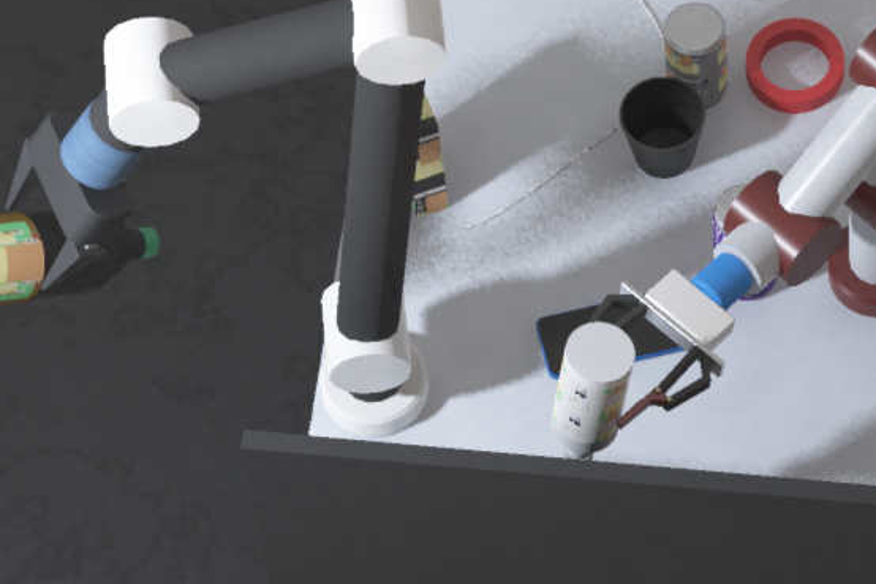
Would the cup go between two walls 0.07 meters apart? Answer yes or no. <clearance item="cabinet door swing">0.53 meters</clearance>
no

